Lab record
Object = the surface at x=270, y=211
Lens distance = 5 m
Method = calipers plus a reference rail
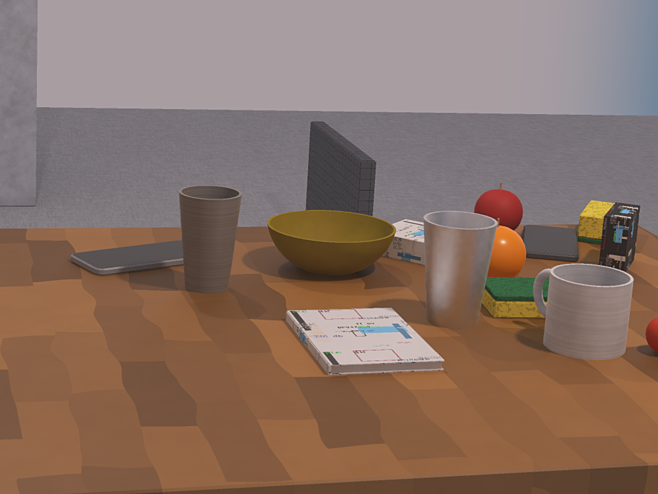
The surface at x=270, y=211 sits 5 m from the camera.
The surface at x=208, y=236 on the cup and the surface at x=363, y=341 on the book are 0.25 m apart.
